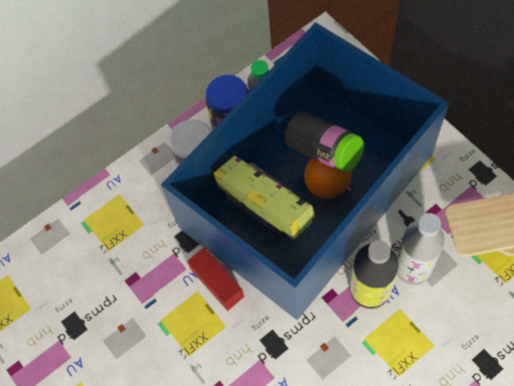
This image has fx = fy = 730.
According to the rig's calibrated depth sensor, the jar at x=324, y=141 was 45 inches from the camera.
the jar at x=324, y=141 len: 5 inches
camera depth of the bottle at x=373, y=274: 41 inches
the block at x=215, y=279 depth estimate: 46 inches
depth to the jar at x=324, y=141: 45 inches
